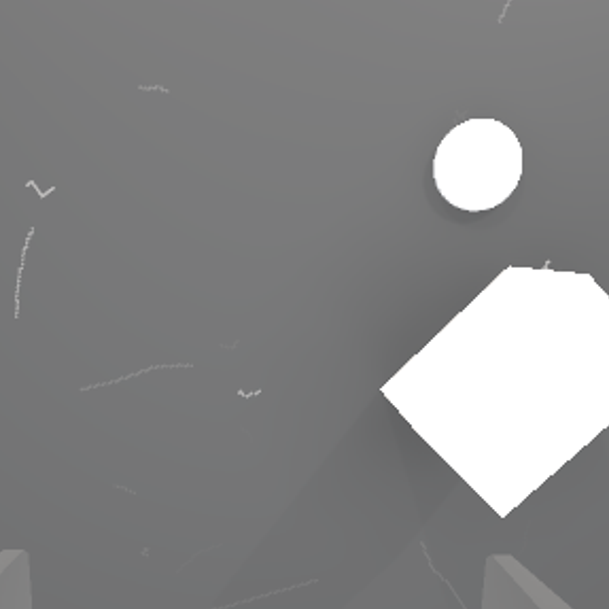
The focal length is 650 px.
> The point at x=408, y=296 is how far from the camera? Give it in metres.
0.155
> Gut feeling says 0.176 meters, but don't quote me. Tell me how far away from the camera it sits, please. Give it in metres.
0.155
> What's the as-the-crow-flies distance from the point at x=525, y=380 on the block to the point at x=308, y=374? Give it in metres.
0.052
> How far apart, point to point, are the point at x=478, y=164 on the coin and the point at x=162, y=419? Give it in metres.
0.093
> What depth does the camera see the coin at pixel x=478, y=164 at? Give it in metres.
0.152
